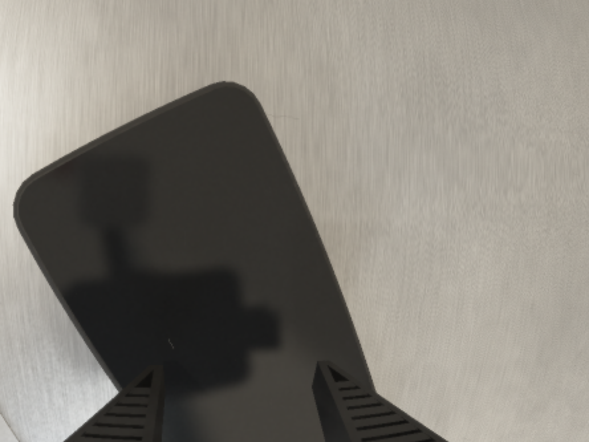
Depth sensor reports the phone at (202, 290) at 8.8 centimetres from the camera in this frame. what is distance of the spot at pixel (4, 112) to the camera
7.1 centimetres from the camera.
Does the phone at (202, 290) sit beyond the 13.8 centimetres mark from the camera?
nope
